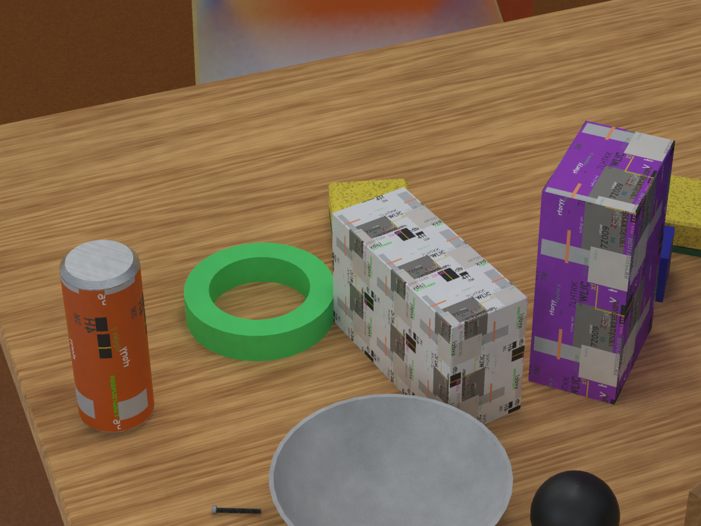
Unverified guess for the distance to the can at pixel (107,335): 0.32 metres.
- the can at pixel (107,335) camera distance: 1.154 metres
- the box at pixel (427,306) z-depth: 1.161 metres
